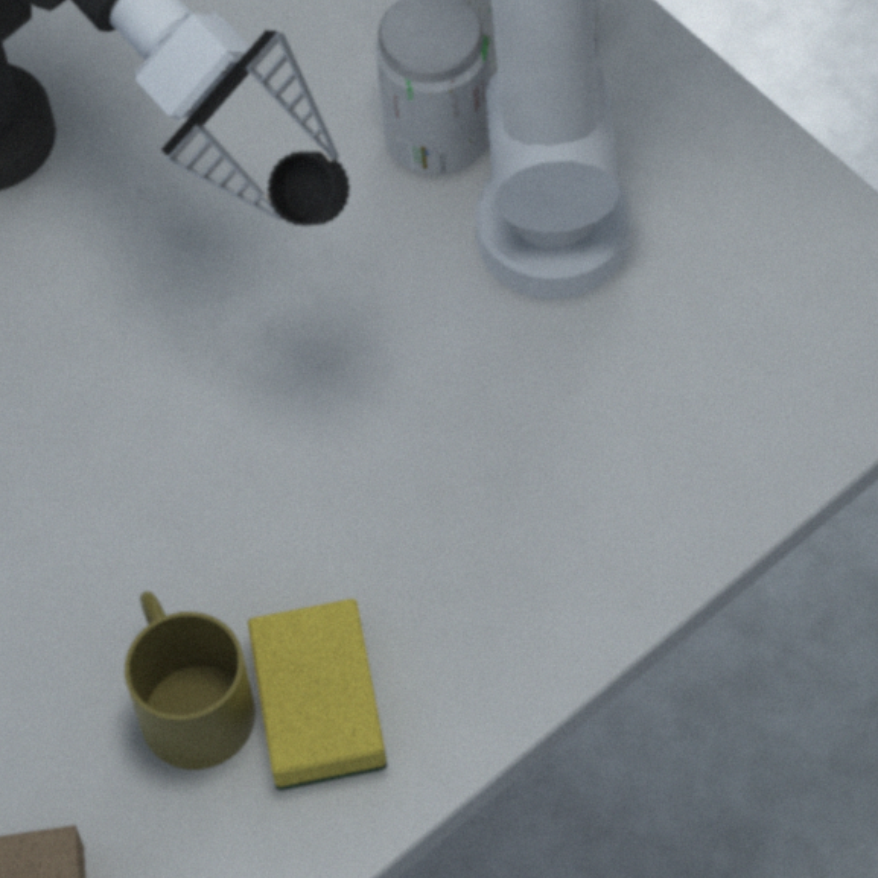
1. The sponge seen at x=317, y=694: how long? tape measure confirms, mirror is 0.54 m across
Approximately 0.12 m.
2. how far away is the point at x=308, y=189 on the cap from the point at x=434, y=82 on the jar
Approximately 0.26 m.
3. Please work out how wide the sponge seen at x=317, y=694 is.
Approximately 0.07 m.
